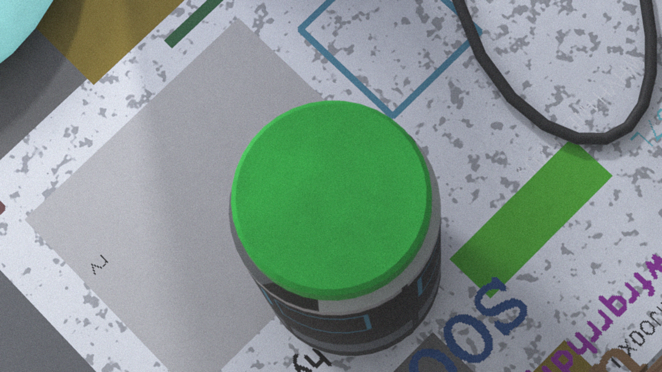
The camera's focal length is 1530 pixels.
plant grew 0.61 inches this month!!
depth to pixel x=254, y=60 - 29.6 inches
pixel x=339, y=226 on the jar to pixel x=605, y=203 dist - 7.6 inches
